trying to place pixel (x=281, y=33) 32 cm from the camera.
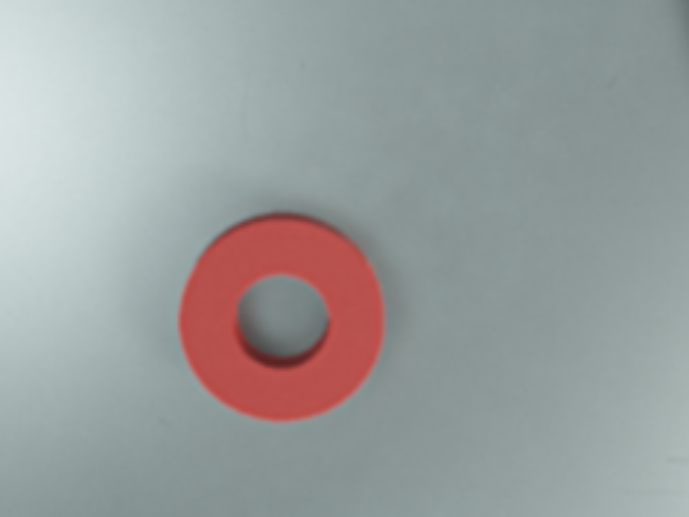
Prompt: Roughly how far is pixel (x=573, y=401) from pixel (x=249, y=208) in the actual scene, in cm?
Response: ~13 cm.

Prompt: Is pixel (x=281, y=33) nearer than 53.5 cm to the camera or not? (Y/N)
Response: Y.

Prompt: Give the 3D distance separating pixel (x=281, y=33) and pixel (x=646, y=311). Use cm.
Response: ~15.4 cm.

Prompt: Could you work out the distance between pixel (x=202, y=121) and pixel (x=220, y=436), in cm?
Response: ~11 cm.

